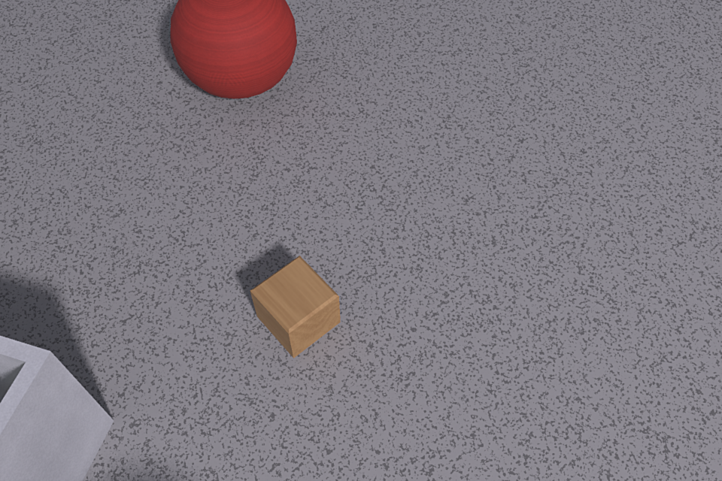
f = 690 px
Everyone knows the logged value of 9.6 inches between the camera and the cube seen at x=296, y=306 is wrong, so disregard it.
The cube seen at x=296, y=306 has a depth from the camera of 12.1 inches.
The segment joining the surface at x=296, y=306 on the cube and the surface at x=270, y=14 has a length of 6.6 inches.
